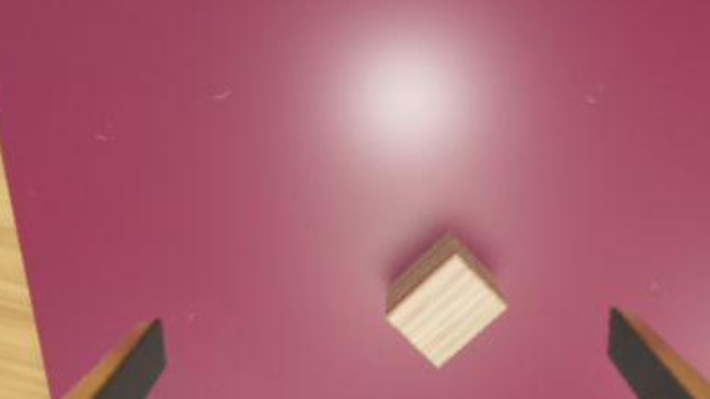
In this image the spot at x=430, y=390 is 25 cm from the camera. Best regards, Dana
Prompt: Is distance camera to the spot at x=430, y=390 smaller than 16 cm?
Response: Nope

